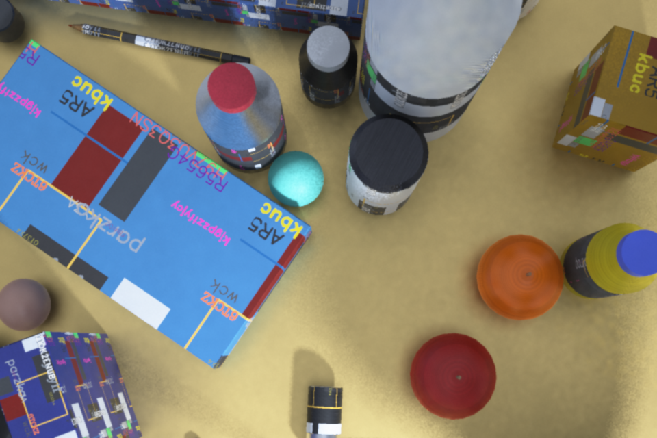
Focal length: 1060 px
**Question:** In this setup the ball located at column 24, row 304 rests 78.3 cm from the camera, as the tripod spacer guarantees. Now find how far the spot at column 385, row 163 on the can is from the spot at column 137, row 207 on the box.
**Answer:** 20 cm.

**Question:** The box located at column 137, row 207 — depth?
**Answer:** 78.3 cm.

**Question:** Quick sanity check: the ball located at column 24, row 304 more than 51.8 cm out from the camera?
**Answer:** Yes.

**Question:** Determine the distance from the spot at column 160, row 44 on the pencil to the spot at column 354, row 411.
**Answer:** 32.5 cm.

